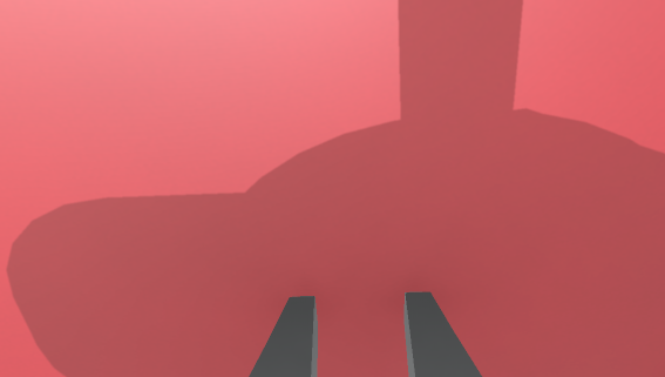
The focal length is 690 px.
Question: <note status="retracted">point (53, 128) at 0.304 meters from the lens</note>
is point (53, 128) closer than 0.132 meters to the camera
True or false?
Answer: True

